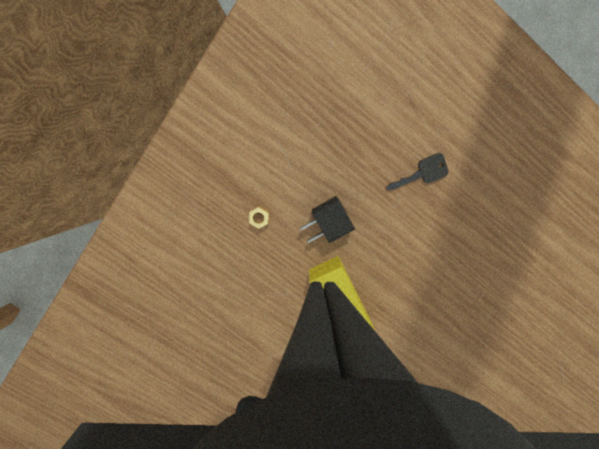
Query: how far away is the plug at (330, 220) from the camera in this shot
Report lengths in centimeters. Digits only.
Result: 23.3
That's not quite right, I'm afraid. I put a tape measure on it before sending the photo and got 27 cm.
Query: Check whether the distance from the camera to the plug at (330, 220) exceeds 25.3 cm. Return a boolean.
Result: true
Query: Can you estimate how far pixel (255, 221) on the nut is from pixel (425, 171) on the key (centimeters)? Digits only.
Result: 17.4
